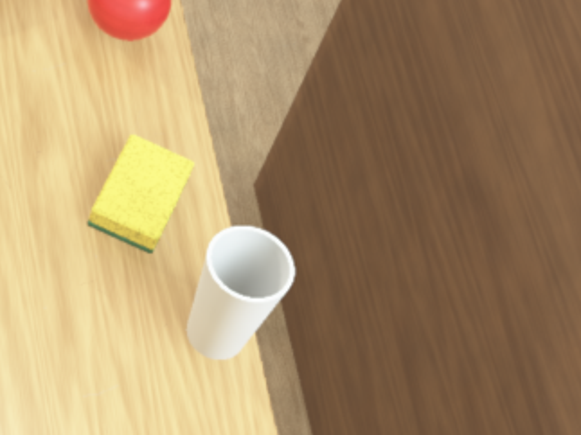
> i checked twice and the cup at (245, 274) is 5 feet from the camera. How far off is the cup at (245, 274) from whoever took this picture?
It's 5 feet away.
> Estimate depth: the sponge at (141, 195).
Depth: 5 feet.
